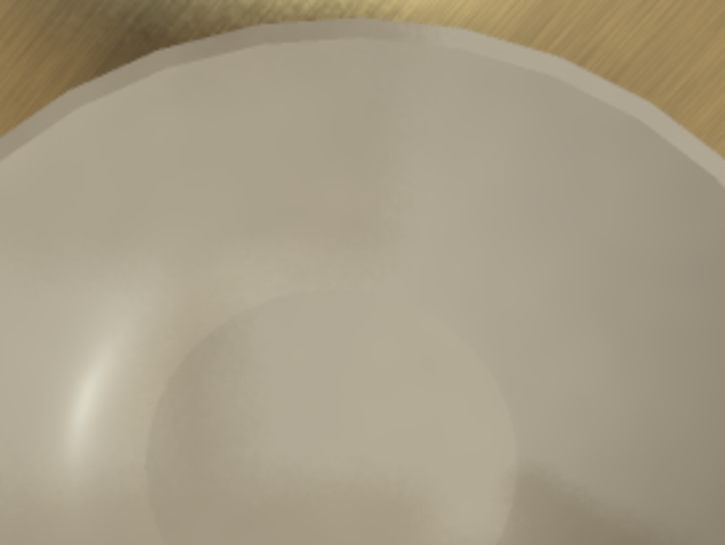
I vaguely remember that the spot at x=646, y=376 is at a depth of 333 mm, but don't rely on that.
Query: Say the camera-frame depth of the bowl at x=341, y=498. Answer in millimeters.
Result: Roughly 284 mm
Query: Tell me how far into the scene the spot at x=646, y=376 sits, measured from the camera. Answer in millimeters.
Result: Roughly 272 mm
